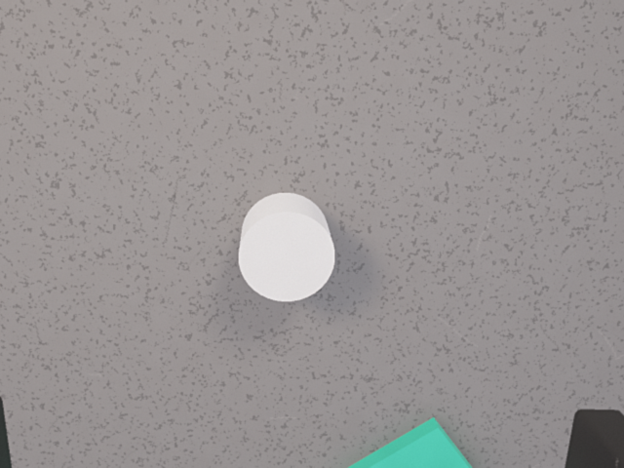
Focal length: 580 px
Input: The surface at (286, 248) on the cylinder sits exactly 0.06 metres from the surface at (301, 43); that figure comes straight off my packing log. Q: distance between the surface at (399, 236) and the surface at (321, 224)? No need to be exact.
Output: approximately 0.04 metres
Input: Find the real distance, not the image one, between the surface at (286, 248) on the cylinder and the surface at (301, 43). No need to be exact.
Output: 0.06 metres
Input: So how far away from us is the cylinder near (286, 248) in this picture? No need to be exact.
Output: approximately 0.17 metres
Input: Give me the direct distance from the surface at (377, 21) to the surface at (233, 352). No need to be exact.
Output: approximately 0.12 metres
